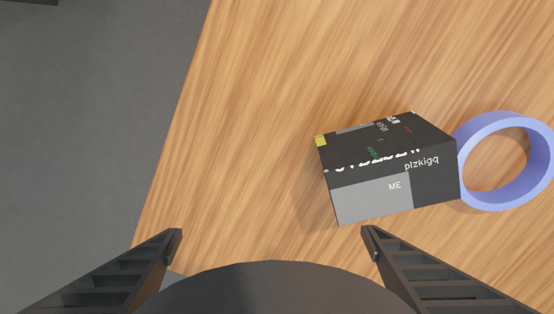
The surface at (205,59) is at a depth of 28 cm.
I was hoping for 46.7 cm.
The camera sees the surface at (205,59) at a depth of 28 cm.
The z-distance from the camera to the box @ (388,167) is 22.5 cm.
